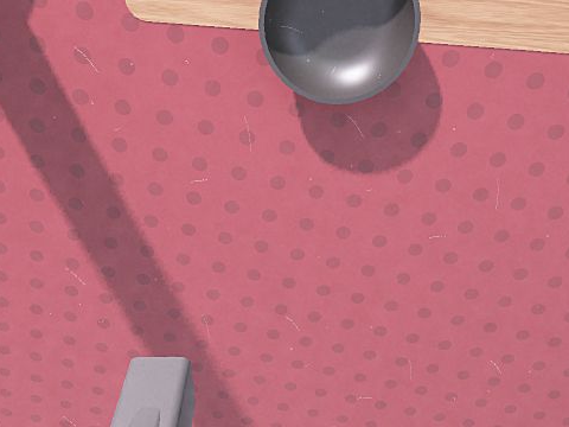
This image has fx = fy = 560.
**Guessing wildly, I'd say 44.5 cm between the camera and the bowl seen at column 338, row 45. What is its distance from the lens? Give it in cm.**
31.8

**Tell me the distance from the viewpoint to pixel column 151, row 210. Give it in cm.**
38.8

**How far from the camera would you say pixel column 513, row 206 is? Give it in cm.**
36.9

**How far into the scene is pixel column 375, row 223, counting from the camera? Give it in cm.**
38.2

